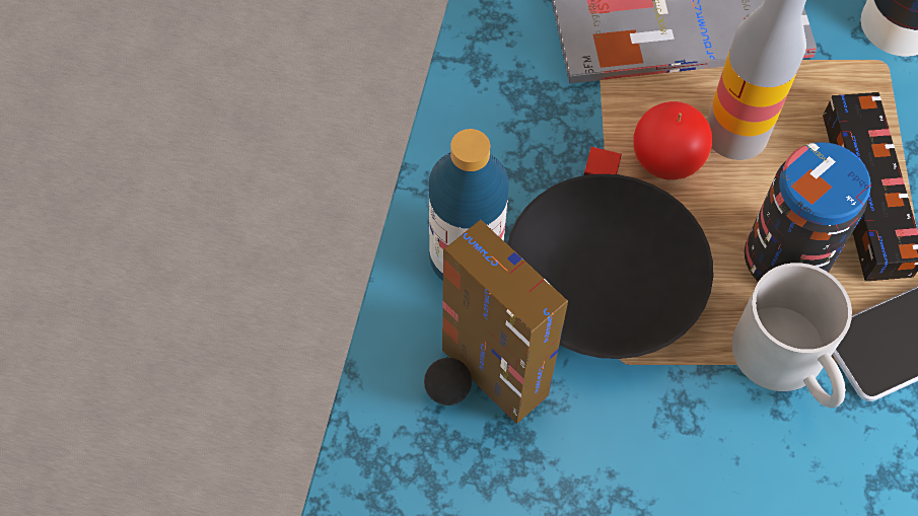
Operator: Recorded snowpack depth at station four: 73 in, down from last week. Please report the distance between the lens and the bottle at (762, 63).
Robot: 43.1 in
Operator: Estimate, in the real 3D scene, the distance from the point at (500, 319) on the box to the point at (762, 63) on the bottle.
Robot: 12.9 in
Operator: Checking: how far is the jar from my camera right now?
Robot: 41.1 in
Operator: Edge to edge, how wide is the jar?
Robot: 2.9 in
